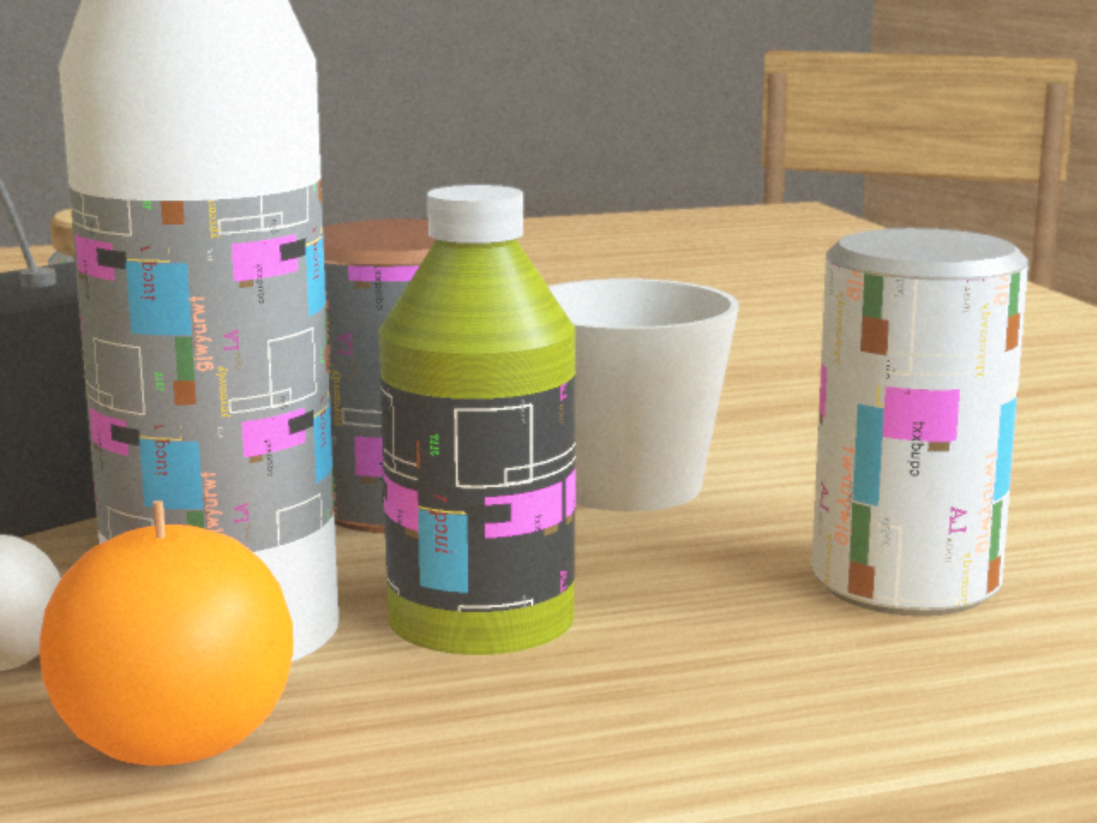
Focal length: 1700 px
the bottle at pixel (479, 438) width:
2.4 inches.
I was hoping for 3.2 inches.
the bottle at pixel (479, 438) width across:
2.4 inches.
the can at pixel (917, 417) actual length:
5.2 inches.
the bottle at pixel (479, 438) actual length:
5.9 inches.
